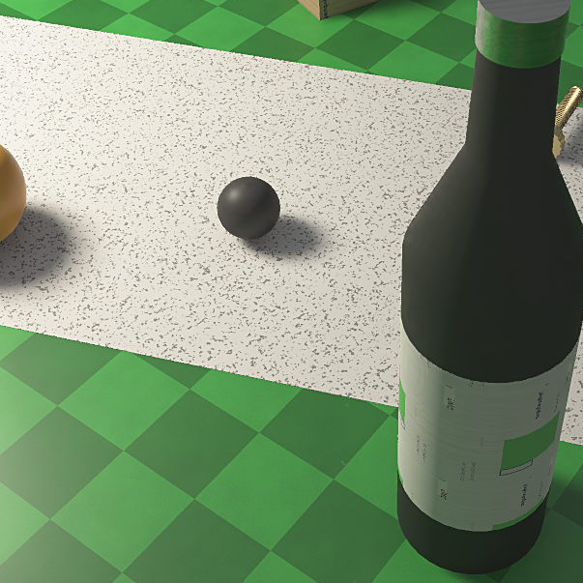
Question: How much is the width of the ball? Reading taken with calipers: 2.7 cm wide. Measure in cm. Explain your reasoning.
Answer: Real size: about 2.7 cm, as given
No estimate is needed, so the answer is 2.7 cm.
